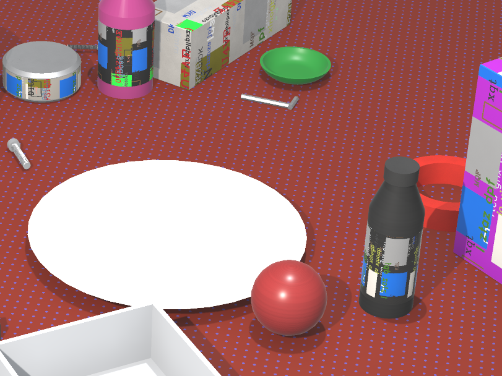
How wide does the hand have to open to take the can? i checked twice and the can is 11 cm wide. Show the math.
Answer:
Physical size ≈ 11.0 cm (from the question)
Answer: 11.0 cm
